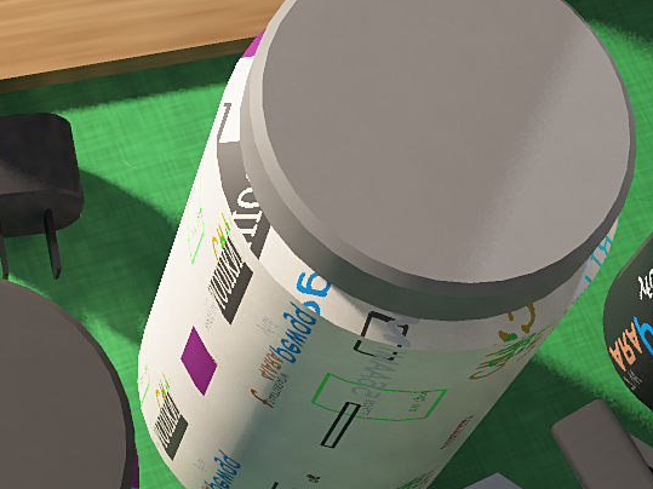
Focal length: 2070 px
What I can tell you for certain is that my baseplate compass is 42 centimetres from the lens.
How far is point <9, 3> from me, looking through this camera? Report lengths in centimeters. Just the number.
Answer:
53.2
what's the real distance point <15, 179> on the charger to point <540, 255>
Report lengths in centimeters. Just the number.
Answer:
16.6
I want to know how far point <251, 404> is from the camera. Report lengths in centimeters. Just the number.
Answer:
42.9
